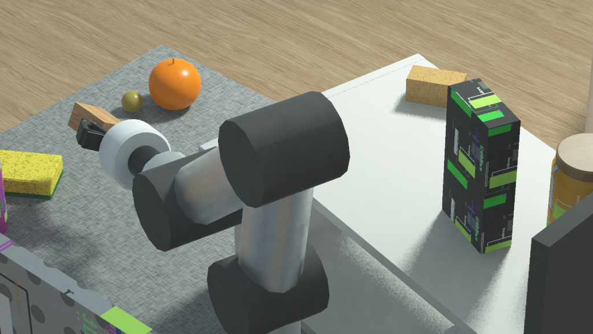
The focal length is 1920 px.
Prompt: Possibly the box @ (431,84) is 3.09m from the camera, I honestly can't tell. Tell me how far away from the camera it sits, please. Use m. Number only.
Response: 2.4

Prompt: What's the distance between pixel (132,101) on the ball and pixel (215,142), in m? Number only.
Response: 0.2

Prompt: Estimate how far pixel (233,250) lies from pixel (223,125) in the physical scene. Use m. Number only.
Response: 0.51

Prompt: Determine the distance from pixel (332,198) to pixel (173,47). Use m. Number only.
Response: 2.07

